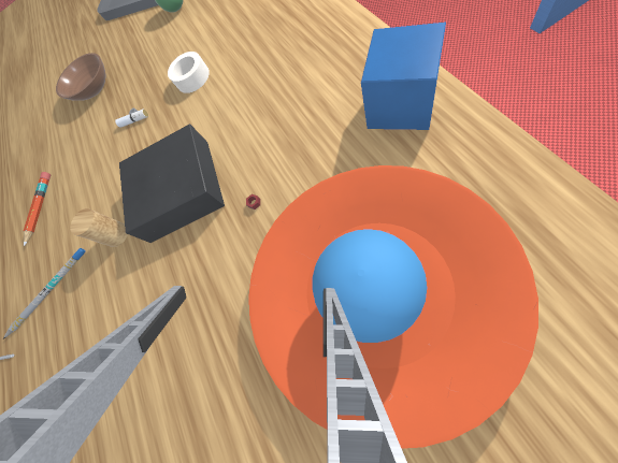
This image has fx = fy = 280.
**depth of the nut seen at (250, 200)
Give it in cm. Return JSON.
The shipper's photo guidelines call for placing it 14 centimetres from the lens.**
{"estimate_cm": 29.1}

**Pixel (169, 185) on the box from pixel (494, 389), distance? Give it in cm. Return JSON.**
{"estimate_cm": 31.2}

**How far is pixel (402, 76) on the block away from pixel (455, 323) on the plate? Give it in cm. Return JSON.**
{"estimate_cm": 18.9}

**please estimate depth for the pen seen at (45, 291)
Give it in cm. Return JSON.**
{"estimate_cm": 32.4}

